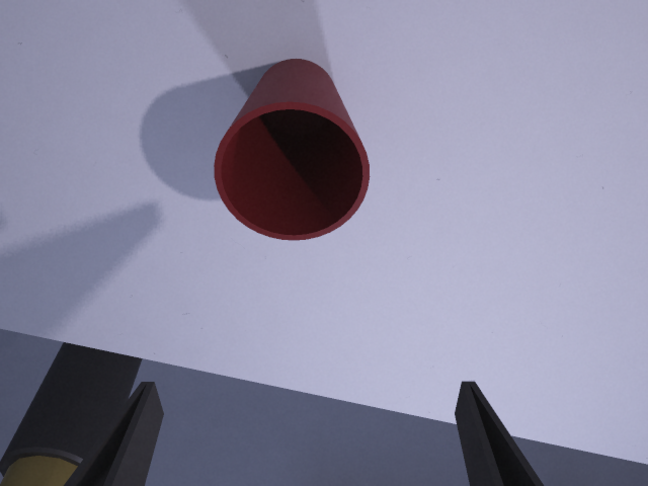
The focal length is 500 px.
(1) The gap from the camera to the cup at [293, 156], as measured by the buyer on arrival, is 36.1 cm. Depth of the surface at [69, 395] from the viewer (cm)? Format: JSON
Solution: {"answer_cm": 64.3}
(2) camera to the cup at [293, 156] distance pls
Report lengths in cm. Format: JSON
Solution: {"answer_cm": 36.1}
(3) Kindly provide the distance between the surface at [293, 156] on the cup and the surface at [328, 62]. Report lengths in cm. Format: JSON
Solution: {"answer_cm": 7.1}
